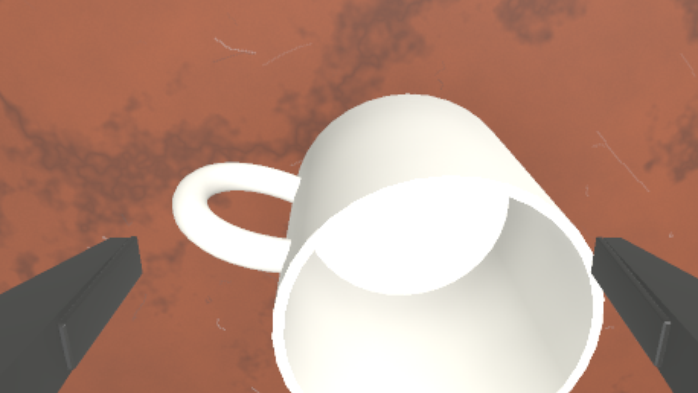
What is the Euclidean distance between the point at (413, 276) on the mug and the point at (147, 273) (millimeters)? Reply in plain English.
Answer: Just about 113 mm.
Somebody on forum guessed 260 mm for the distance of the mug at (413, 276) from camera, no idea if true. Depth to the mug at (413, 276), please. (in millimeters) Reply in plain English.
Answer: Estimated at 248 mm.
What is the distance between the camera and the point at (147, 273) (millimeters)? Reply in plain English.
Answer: 249 mm, roughly.
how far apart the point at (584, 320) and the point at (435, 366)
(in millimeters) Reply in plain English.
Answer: About 63 mm, straight-line.
